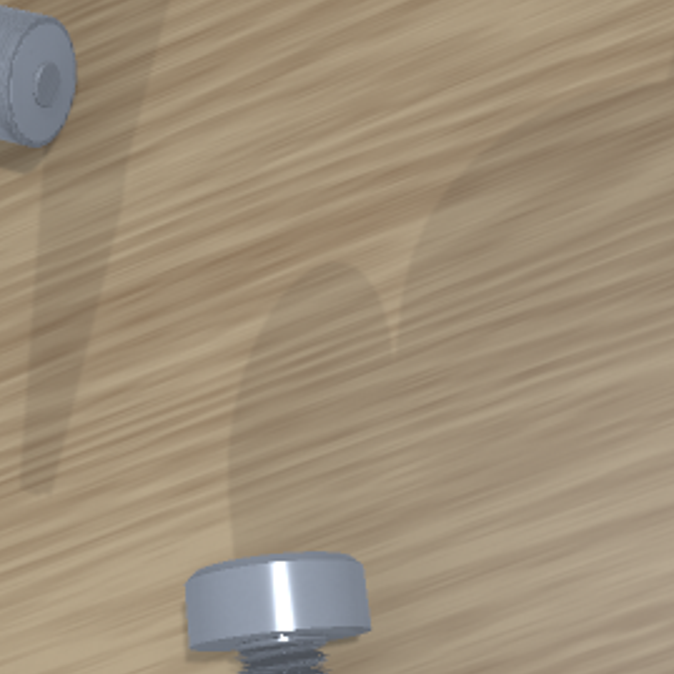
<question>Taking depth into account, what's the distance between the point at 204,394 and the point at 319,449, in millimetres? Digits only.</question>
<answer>26</answer>
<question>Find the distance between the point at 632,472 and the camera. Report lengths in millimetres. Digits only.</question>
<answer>180</answer>
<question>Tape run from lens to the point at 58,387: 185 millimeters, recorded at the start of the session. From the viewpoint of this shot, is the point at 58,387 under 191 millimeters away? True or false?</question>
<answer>True</answer>
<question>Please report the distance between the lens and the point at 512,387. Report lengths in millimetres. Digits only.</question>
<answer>174</answer>
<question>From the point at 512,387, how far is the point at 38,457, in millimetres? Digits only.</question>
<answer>86</answer>
